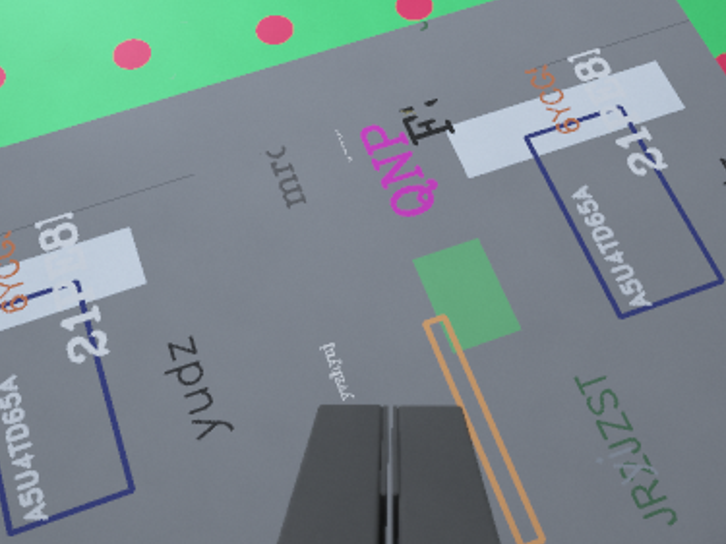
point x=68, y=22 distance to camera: 31.3 cm
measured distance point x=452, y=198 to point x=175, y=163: 7.1 cm
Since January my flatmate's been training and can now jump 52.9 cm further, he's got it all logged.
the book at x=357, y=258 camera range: 23.9 cm
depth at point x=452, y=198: 24.6 cm
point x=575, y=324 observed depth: 22.9 cm
